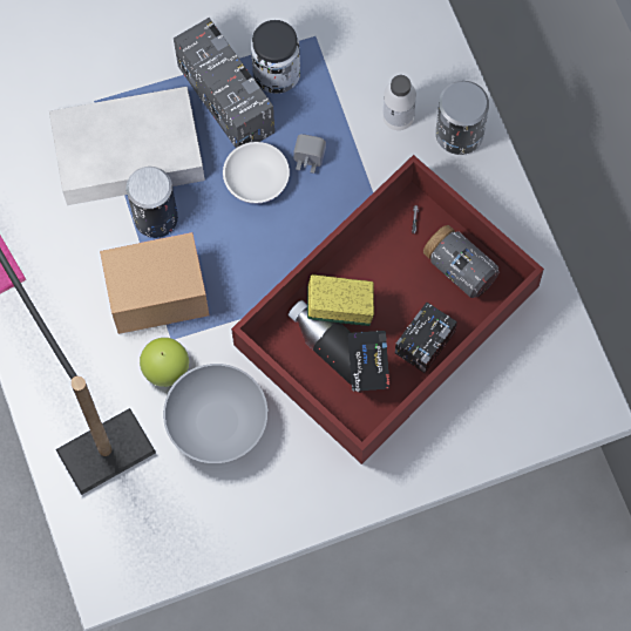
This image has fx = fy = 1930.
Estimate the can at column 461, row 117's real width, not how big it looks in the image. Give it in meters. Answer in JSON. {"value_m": 0.07}
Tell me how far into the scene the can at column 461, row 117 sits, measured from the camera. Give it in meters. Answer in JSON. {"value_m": 2.83}
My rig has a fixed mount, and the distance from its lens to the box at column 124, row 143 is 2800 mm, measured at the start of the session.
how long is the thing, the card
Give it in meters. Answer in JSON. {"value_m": 0.08}
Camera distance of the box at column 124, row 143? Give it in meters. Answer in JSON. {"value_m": 2.8}
